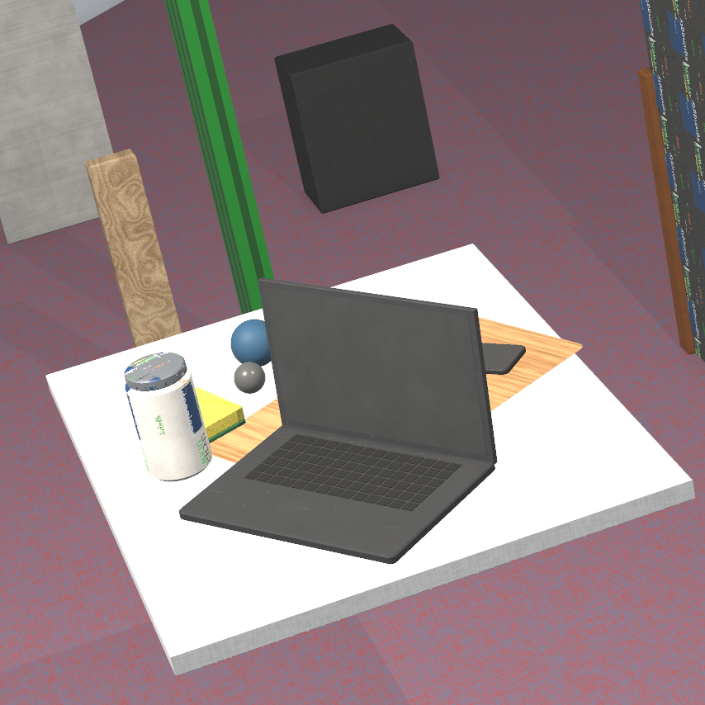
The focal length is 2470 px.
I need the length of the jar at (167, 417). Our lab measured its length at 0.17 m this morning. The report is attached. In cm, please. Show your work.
Actual span = 17.0 cm (as stated)
Answer: 17.0 cm
